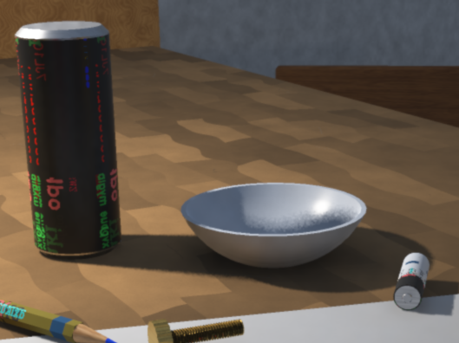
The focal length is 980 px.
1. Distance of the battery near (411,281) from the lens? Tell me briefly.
Roughly 0.498 metres from the viewpoint.
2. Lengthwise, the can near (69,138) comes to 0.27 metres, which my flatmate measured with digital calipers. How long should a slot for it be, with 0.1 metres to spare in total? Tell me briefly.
It works out to 0.37 metres.
